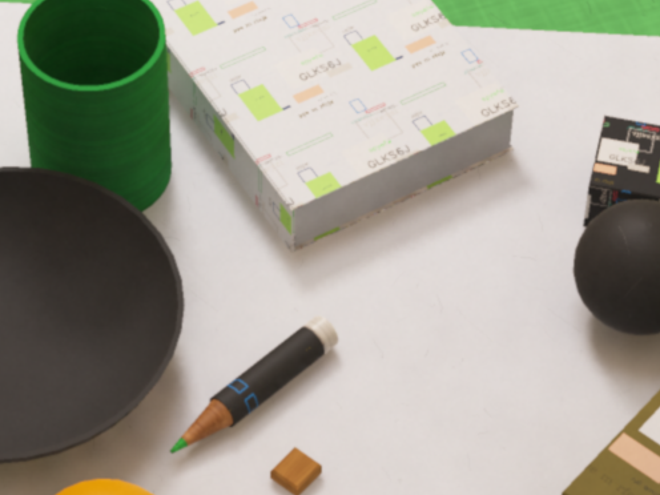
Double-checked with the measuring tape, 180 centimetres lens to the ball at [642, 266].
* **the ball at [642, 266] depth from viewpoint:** 180 centimetres
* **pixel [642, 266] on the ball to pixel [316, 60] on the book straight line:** 29 centimetres
